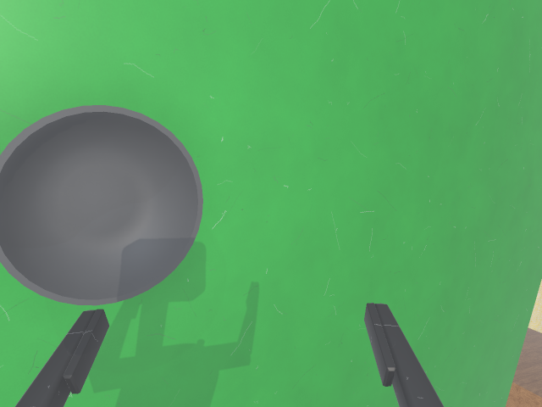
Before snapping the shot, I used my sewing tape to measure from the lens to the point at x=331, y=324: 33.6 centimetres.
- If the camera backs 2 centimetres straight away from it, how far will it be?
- That would be 35.6 centimetres.
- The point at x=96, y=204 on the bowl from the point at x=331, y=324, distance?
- I get 22.5 centimetres.
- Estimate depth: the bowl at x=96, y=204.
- The depth is 20.5 centimetres.
